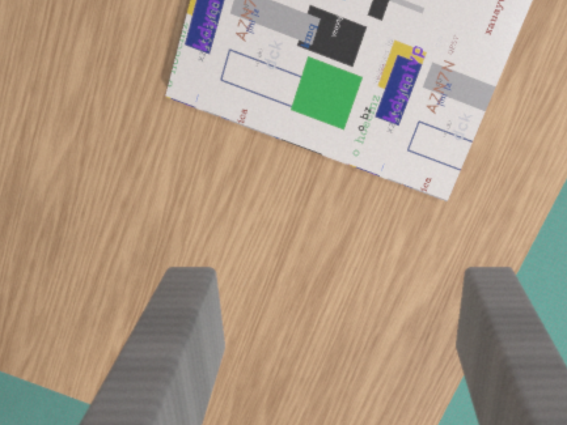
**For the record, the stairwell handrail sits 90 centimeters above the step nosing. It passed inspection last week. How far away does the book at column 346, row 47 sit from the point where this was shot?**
35.1 centimeters

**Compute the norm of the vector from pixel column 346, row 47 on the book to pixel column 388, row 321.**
20 centimeters

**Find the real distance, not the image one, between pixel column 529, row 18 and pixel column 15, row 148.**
37 centimeters

